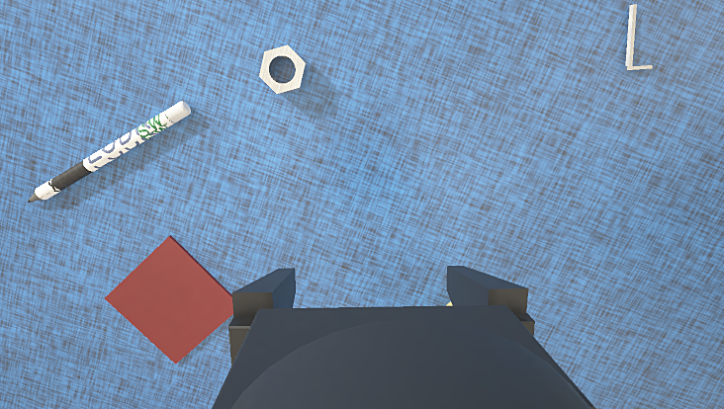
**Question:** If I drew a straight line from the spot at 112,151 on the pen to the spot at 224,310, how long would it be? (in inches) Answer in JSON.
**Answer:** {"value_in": 5.2}

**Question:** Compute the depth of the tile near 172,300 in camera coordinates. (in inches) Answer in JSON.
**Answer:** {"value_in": 10.7}

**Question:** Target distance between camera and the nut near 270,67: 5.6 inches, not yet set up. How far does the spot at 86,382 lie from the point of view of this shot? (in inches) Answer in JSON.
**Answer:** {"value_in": 11.5}

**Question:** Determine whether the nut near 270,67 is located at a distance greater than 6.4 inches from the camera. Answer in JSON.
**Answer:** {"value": true}

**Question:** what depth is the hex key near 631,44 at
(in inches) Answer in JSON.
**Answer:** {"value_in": 9}

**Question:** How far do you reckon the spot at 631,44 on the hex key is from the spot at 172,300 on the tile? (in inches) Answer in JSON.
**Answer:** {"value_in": 13.7}

